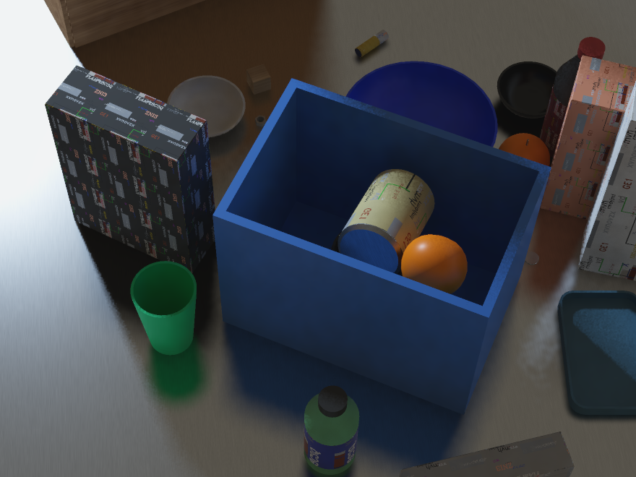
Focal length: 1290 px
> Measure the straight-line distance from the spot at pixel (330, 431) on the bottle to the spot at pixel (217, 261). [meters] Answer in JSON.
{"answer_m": 0.22}
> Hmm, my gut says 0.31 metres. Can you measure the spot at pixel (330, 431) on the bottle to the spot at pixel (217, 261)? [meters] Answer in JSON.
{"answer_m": 0.22}
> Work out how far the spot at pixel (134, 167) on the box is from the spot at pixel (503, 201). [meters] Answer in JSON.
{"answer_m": 0.41}
